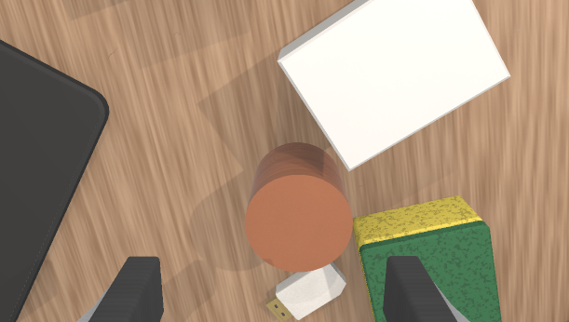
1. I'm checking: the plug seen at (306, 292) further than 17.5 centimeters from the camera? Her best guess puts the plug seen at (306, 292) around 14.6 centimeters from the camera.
Yes.
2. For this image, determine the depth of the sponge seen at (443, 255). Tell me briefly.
Approximately 19 centimeters.
